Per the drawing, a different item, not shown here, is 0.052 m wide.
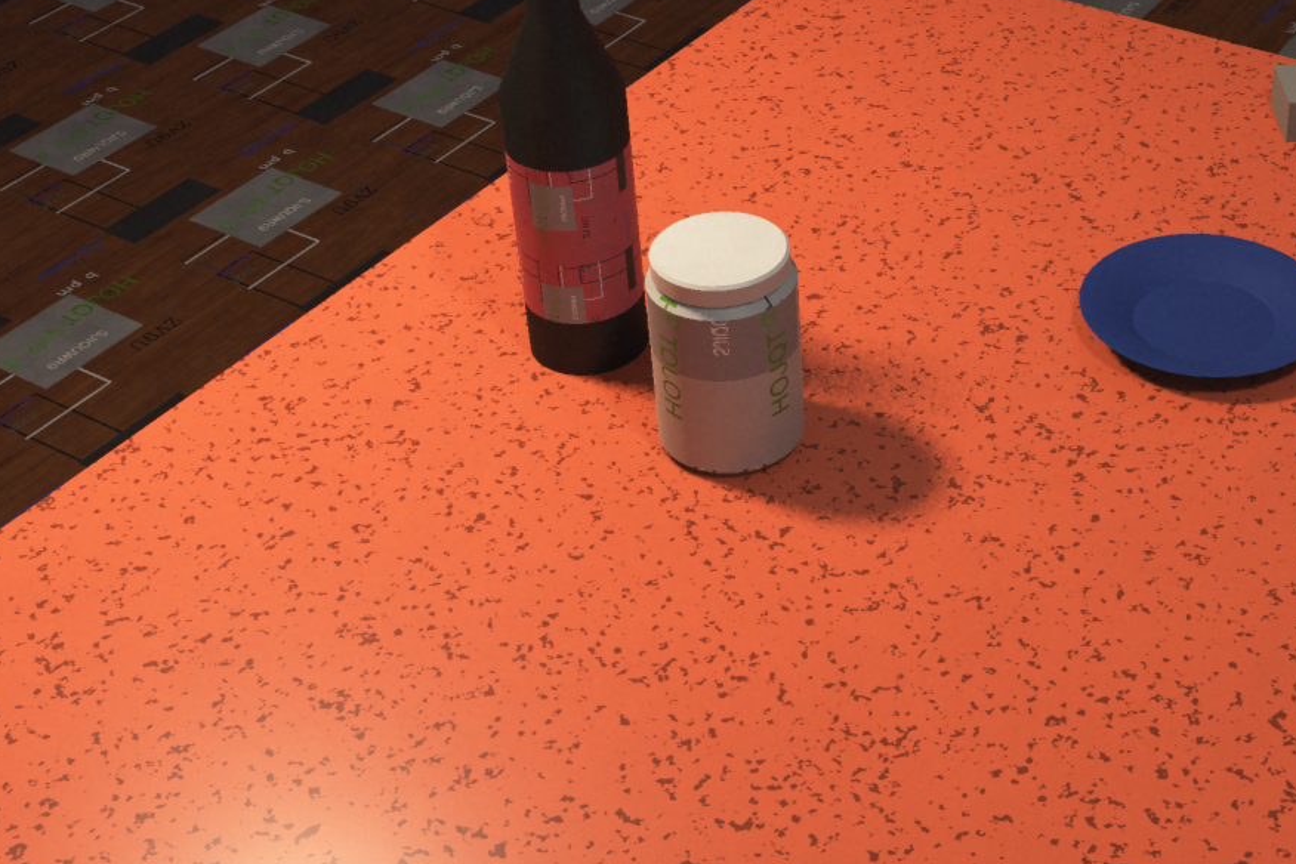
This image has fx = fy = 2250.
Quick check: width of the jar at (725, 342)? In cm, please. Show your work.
Distance ~ 129.6 cm
Endpoints: (651, 349), (799, 336)
Apparent span = sqrt((799 - 651)**2 + (349 - 336)**2) = 149 px
True span = distance * apparent span / focal length = 129.6 * 149 / 2250 = 8.6 cm
